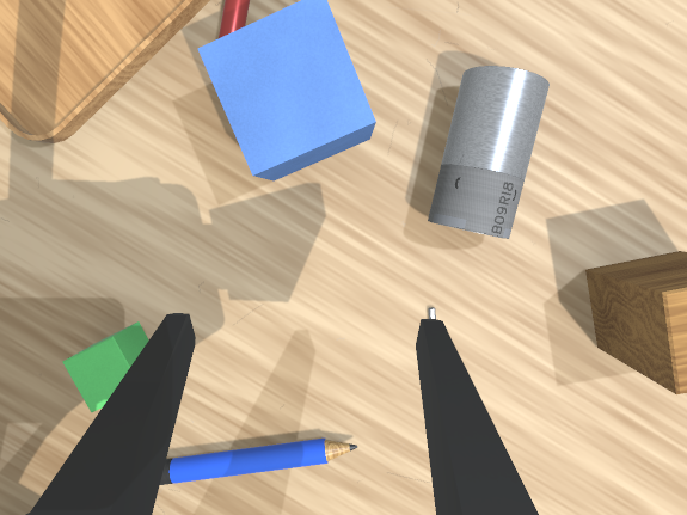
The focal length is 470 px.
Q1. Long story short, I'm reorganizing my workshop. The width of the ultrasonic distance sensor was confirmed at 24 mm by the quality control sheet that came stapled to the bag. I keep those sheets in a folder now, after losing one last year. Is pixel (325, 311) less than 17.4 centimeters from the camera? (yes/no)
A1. no

